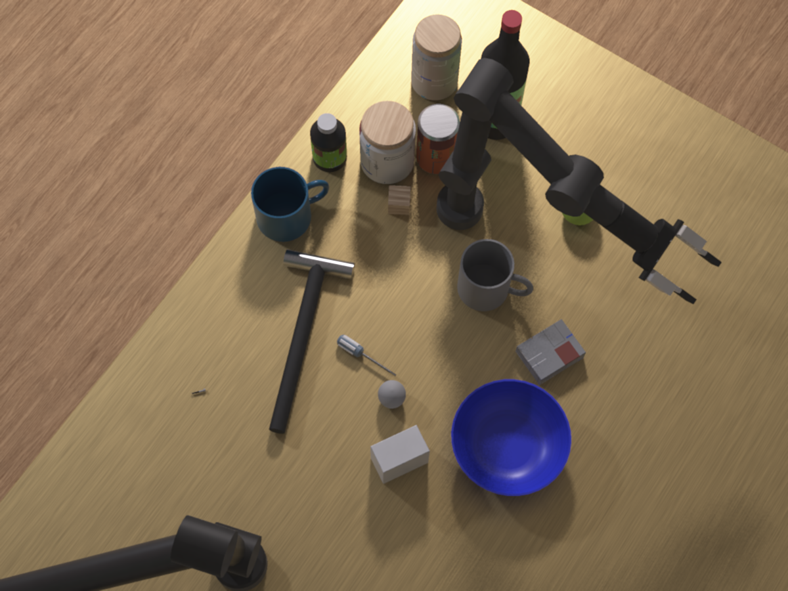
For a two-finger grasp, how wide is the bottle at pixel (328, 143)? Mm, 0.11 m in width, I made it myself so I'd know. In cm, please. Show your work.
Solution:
Physical size = 11.0 cm (your figure)
No estimate is needed, so the answer is 11.0 cm.
